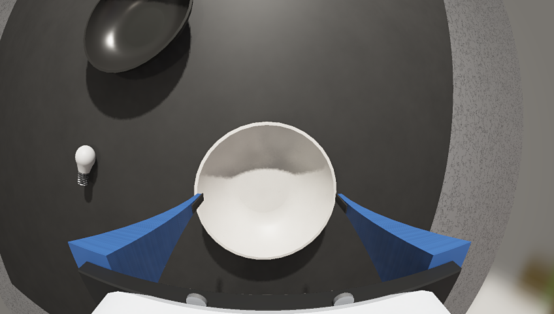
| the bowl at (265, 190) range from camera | 9.5 inches |
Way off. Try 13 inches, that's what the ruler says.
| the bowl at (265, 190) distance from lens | 13 inches |
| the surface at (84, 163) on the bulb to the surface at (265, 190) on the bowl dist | 12.4 inches |
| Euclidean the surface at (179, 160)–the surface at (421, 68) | 20.5 inches |
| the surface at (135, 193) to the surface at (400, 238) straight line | 14.6 inches |
